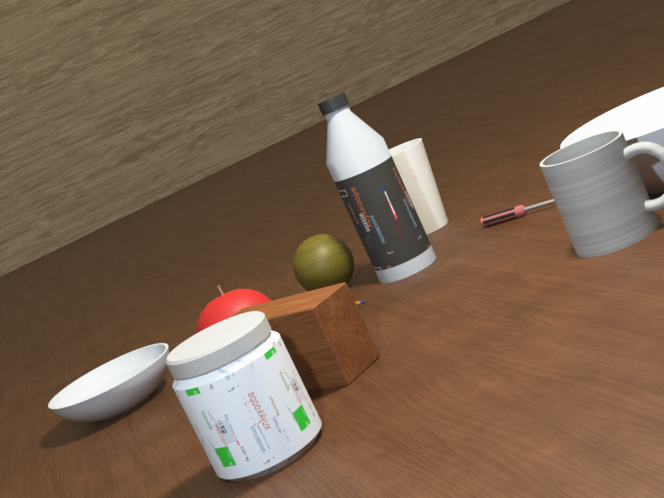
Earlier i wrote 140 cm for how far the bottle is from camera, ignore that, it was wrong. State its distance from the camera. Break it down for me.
Real size ~ 19.8 cm
Opposite edges: (330, 97), (410, 275)
Size in the image = sqrt((410 - 330)**2 + (275 - 97)**2) = 195 px
Focal length ~ 1100 px
Depth = focal length * real size / size in the image = 1100 * 19.8 / 195 = 111.7 cm
